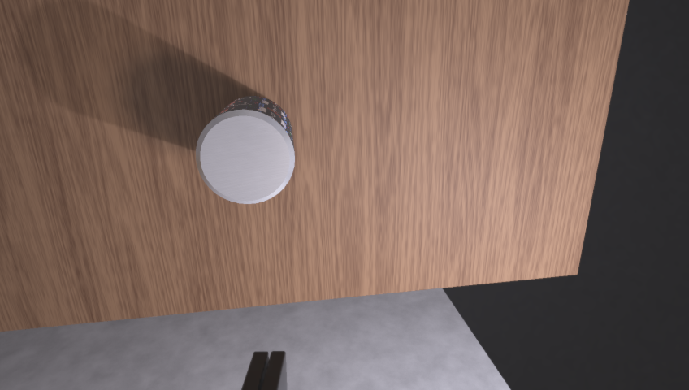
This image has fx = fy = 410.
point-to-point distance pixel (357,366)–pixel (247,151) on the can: 62.8 cm
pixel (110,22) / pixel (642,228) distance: 159.8 cm
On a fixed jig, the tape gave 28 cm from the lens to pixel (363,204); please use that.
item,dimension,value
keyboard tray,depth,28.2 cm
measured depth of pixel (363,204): 28 cm
